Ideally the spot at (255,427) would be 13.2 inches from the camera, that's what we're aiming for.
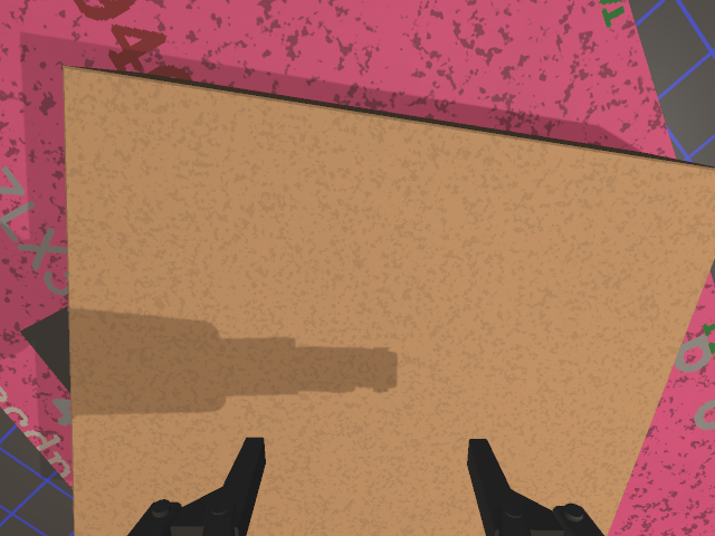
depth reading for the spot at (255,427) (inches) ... 8.2
